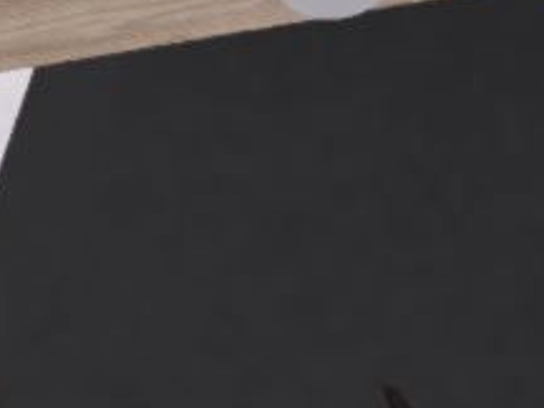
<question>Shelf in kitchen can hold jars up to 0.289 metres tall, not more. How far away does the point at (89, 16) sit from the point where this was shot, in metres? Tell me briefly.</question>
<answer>Approximately 0.397 metres.</answer>
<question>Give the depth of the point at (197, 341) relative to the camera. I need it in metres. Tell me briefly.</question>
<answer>0.679 metres from the camera.</answer>
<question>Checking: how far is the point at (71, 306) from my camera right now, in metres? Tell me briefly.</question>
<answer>Depth: 0.727 metres.</answer>
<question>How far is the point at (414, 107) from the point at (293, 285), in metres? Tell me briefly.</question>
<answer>It's about 0.274 metres.</answer>
